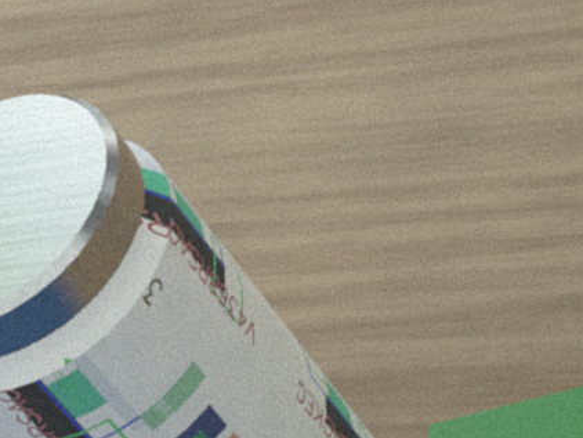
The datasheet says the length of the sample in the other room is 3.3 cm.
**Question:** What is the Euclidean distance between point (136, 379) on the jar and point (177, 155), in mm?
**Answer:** 224

